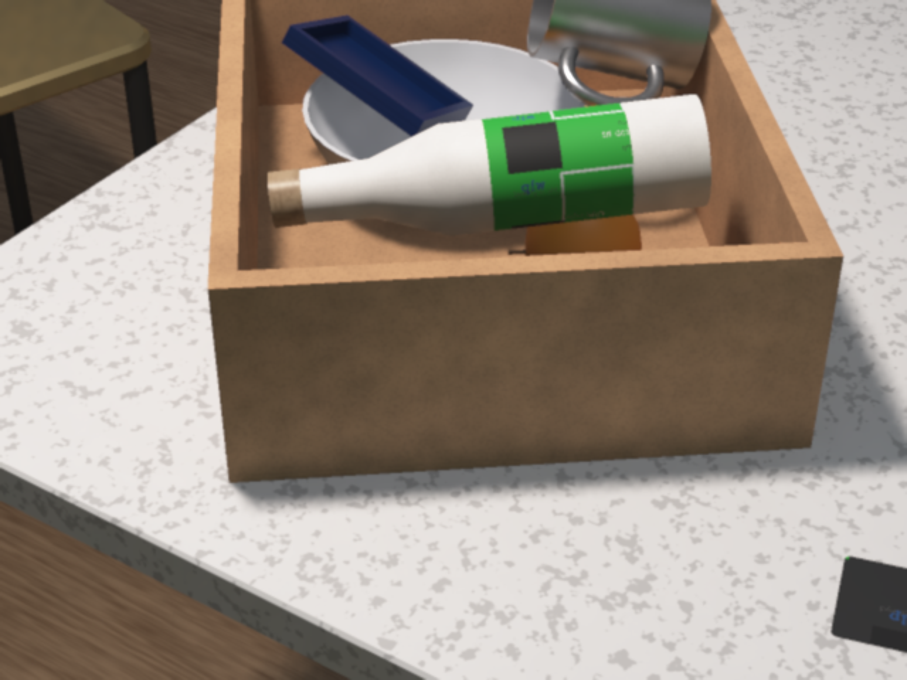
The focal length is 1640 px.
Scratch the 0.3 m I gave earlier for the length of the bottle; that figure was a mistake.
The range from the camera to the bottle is 0.851 m.
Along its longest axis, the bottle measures 0.231 m.
